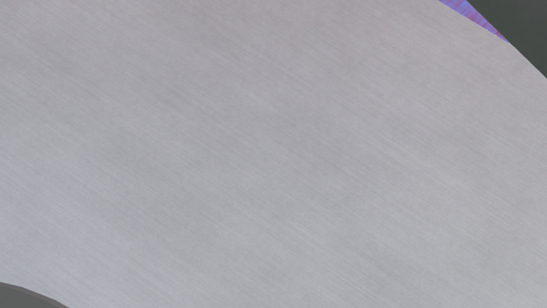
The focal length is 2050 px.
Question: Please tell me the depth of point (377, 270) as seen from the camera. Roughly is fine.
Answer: Roughly 24 in

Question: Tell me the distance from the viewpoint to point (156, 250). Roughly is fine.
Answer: Roughly 24 in

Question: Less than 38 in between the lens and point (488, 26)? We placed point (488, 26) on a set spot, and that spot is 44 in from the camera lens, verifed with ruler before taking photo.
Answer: Nope

